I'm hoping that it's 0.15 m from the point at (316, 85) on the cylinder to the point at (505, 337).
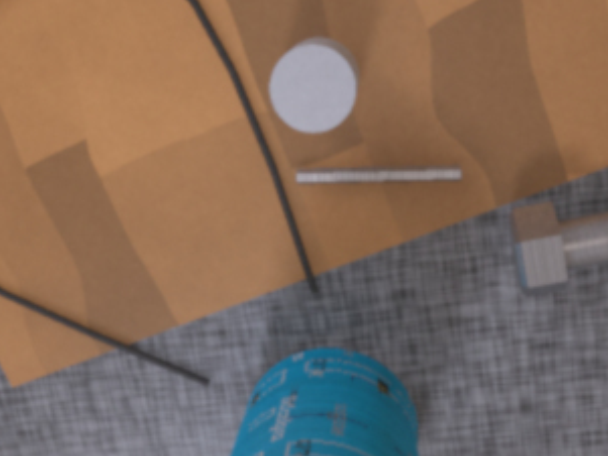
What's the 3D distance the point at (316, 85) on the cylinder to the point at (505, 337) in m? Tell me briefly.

approx 0.134 m

